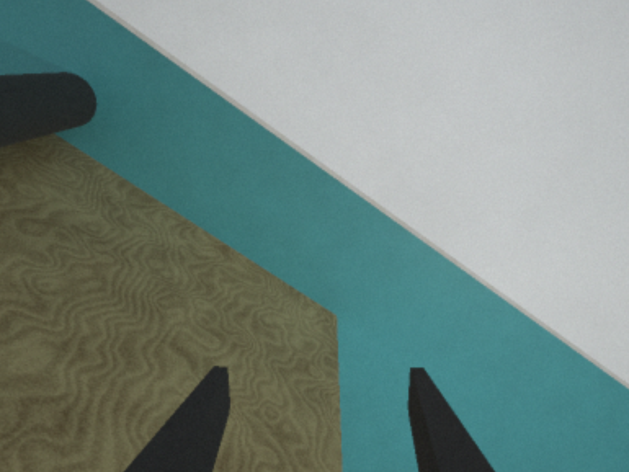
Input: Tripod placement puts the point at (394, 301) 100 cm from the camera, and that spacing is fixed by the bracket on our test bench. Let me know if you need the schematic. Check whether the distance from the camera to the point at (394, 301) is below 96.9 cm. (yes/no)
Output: no
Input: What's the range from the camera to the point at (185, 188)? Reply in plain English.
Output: It's 92.8 cm away.
